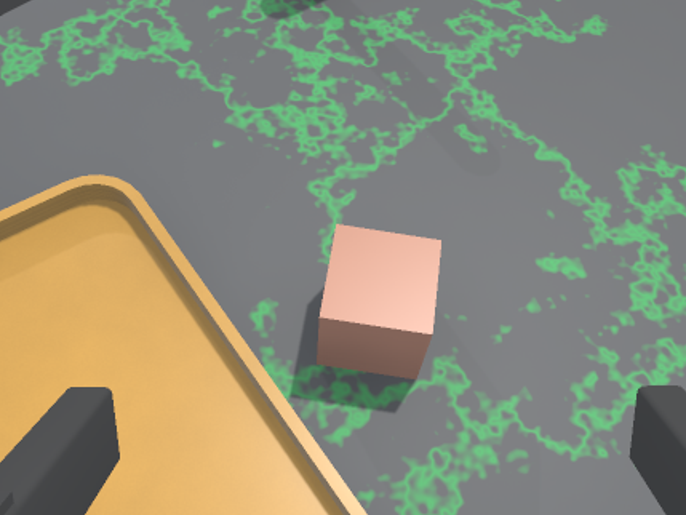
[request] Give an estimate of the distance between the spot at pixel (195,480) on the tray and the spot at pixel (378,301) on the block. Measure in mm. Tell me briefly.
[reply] 85 millimeters
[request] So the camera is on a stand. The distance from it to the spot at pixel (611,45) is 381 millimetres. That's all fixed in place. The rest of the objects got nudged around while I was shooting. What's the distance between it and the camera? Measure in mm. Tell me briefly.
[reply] 381 millimeters from the camera.
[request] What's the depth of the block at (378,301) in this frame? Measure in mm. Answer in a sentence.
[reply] It's 251 millimeters away.
